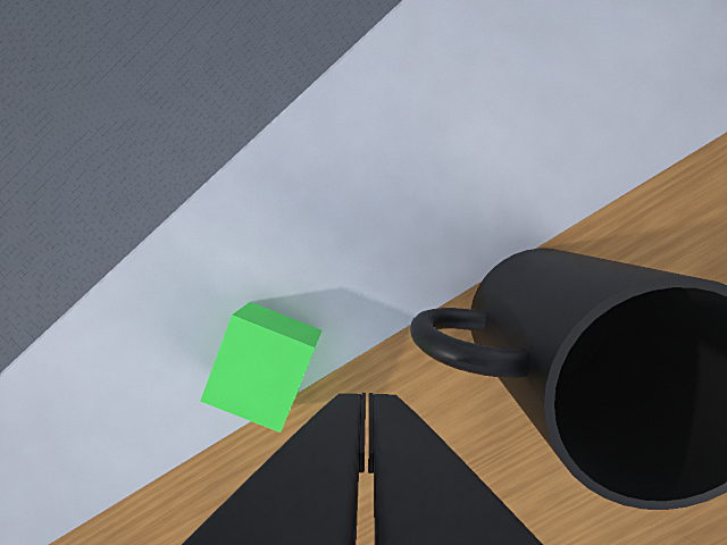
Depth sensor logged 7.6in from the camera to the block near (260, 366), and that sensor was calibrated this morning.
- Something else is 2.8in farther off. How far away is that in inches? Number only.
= 10.4
